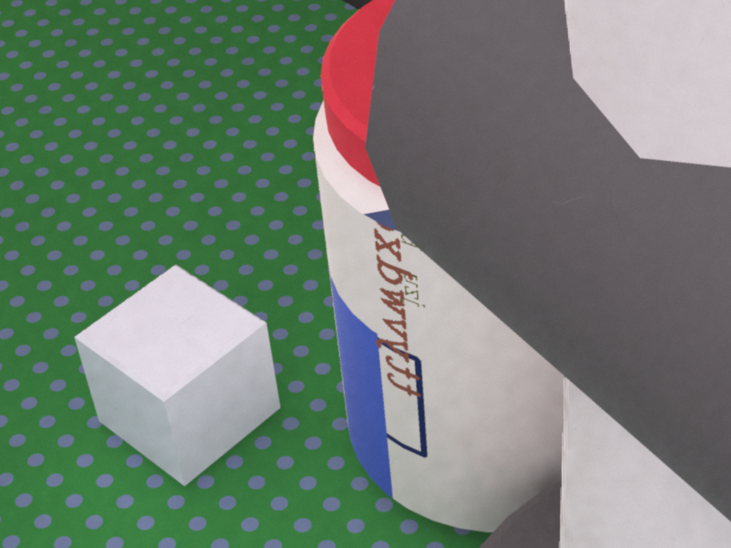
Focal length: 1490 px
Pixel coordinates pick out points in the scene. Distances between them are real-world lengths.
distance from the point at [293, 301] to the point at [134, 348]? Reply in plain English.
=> Straight-line distance, the point at [293, 301] to the point at [134, 348]: 7.6 centimeters.
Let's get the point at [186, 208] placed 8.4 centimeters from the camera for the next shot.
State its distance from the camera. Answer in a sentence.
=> In camera coordinates, the point at [186, 208] has a depth of 50.7 centimeters.
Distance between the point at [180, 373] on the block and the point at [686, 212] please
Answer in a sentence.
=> The direct distance between the point at [180, 373] on the block and the point at [686, 212] works out to 22.7 centimeters.
